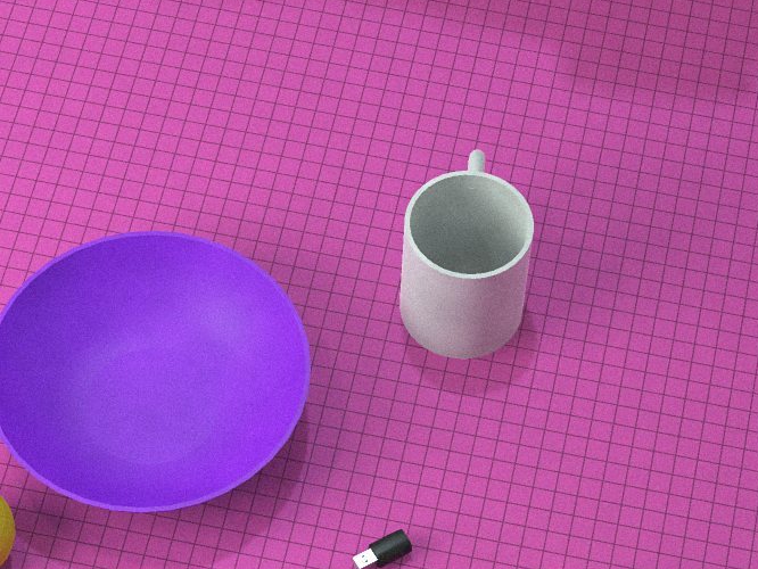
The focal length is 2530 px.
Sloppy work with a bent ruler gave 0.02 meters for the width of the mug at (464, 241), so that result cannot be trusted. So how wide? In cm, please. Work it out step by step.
Distance from the camera ≈ 147.0 cm
Edges: (404, 250), (530, 257)
Span in pixels = √((530 − 404)² + (257 − 250)²) = 126 px
Real span = distance from the camera × span in pixels / focal length = 147.0 × 126 / 2530 = 7.3 cm
